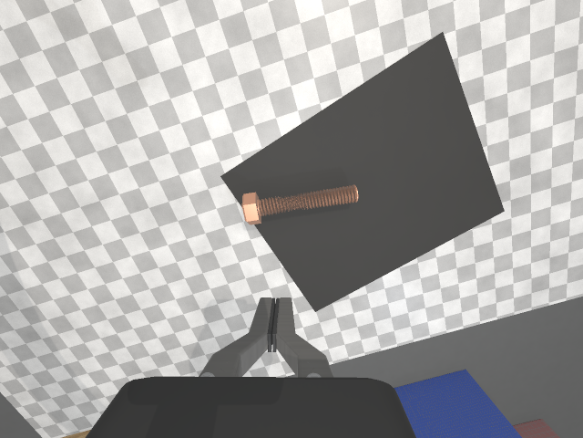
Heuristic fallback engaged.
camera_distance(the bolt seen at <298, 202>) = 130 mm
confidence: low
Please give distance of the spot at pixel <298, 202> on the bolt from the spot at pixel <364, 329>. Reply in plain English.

217 mm or so.

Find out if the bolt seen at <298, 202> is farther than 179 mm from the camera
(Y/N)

Y.

